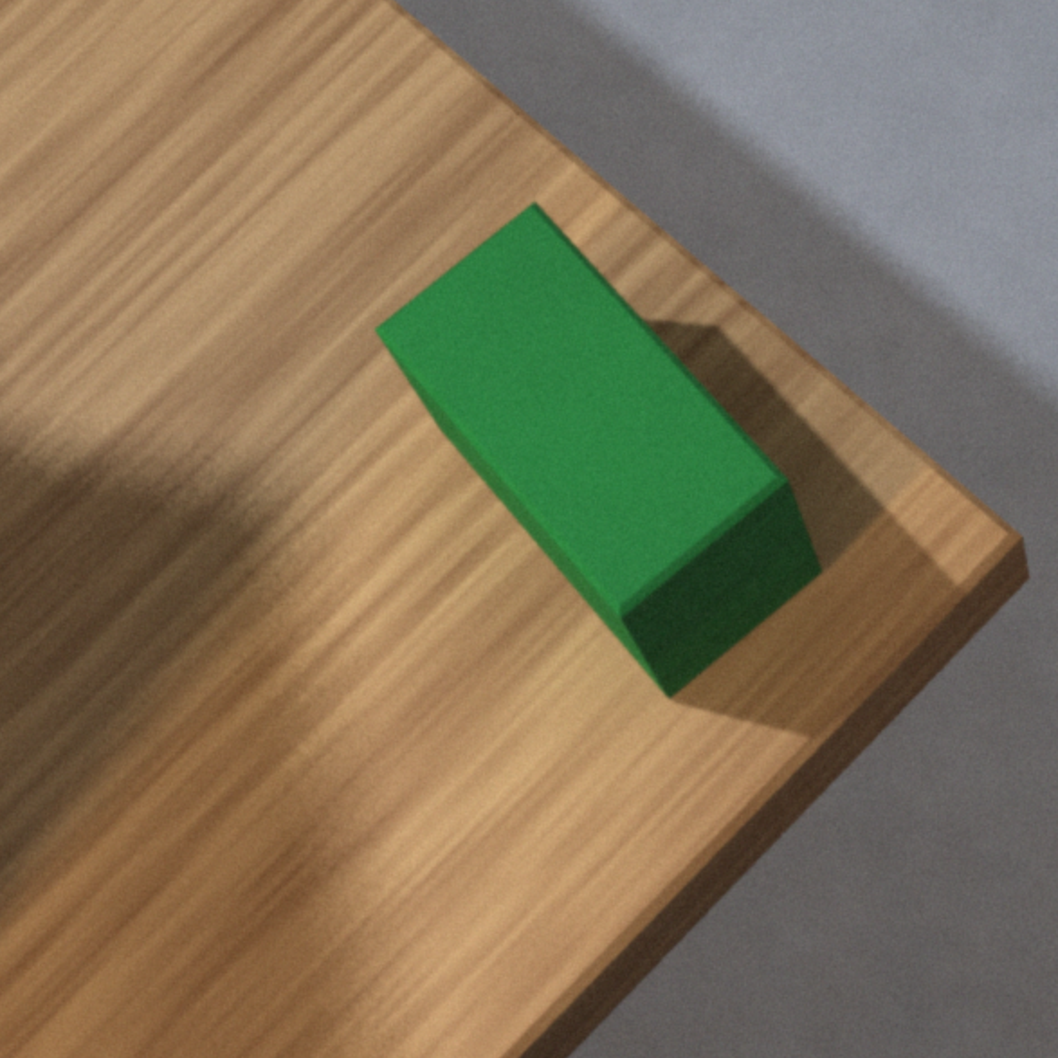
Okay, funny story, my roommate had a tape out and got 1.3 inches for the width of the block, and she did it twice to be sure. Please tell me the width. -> 1.3 inches
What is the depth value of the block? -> 16.6 inches
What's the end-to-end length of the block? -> 2.9 inches
